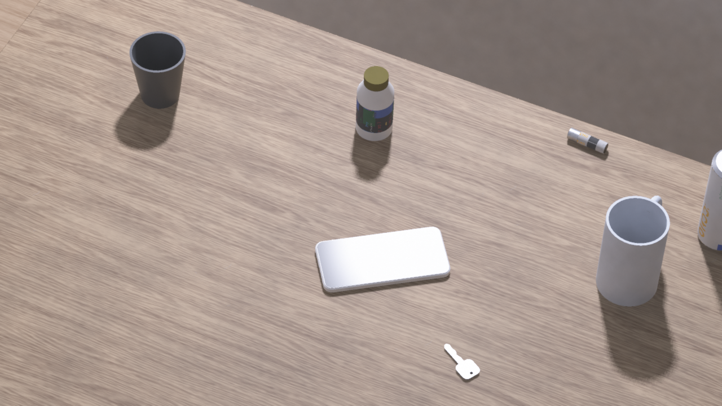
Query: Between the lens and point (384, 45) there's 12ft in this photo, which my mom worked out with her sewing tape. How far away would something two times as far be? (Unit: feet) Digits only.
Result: 24
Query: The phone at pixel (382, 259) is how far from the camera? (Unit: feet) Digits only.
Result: 9.4
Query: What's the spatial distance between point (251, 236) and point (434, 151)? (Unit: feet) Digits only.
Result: 0.9
